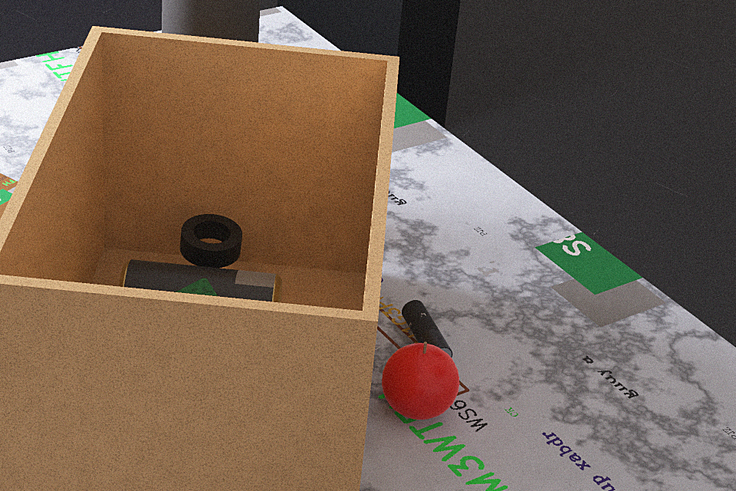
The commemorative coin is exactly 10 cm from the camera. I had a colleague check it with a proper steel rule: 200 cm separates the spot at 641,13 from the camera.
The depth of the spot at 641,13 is 200 cm.
